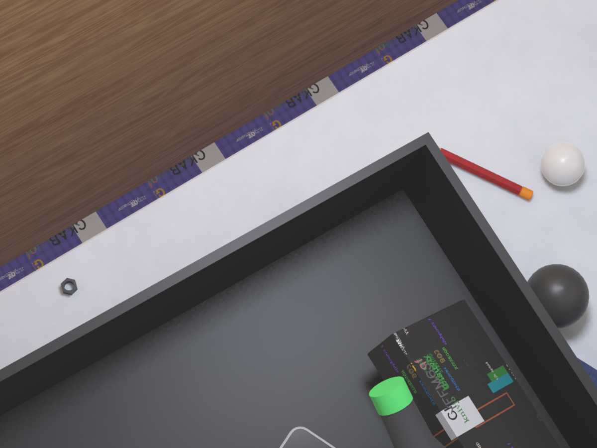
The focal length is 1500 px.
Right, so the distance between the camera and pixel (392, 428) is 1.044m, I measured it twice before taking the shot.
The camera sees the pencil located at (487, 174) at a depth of 1.222m.
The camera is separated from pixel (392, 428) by 1.044m.
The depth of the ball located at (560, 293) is 1.154m.
